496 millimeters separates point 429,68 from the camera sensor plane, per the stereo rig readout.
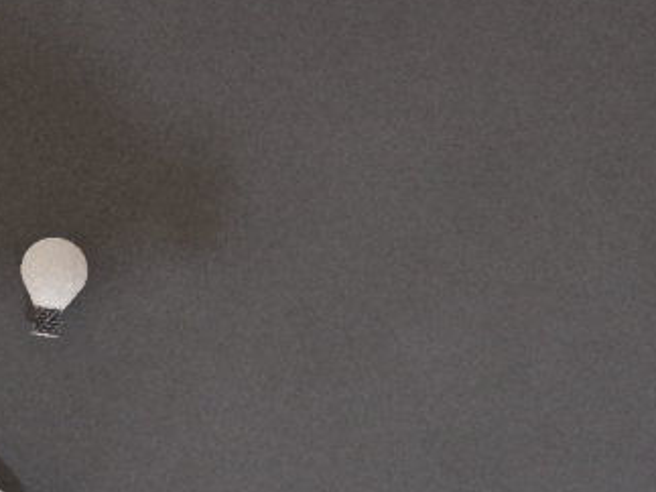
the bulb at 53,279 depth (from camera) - 423 millimeters.
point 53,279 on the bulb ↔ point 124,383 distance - 74 millimeters.
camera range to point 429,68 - 496 millimeters.
